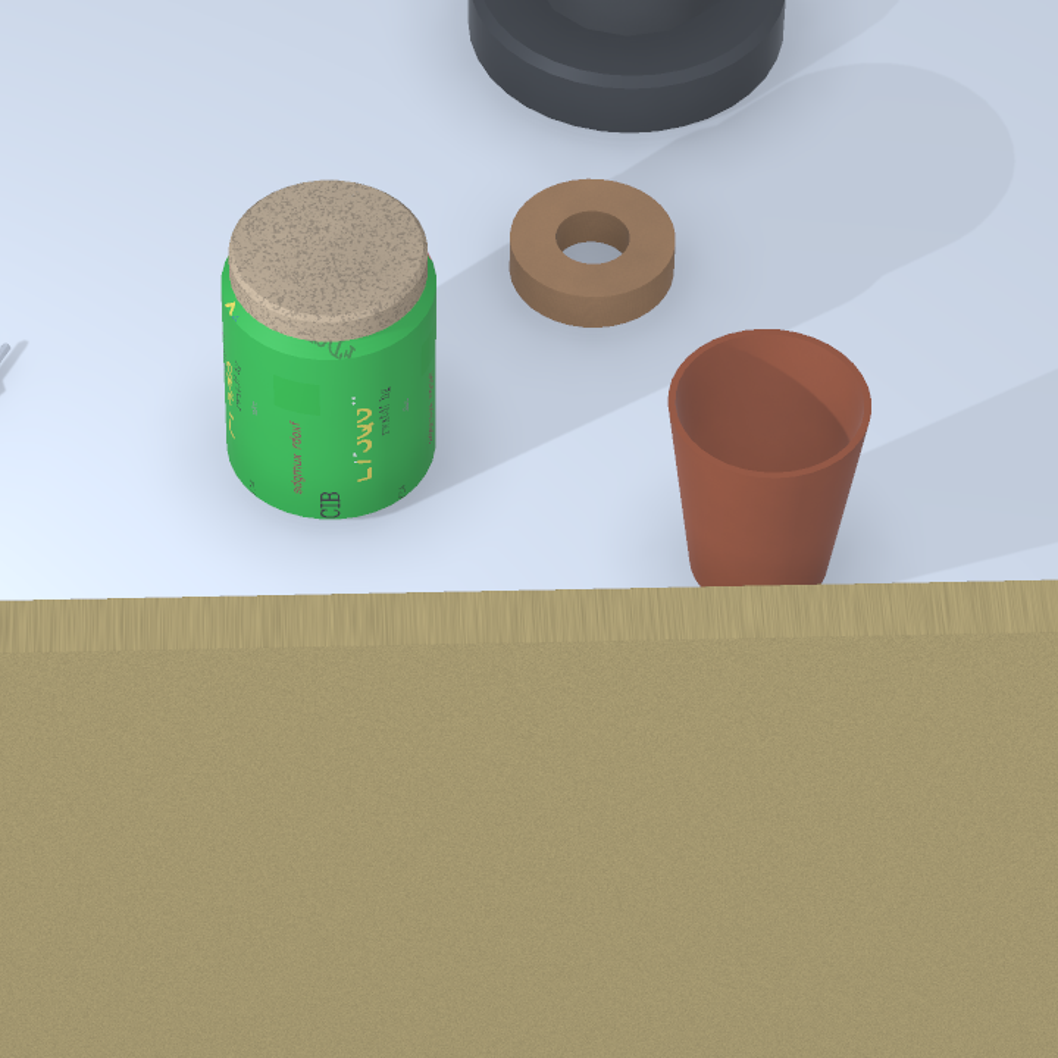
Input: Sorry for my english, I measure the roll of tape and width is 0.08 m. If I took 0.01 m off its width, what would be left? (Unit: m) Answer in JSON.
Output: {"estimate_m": 0.07}
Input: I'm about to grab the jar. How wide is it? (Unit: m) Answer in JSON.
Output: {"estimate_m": 0.1}
